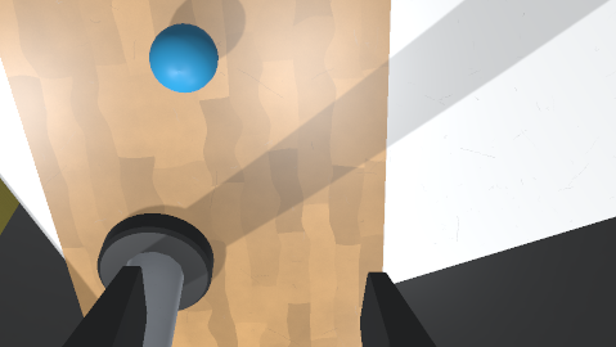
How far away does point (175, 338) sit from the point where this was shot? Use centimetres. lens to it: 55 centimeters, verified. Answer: 55
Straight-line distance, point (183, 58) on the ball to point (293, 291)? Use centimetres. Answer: 24.3
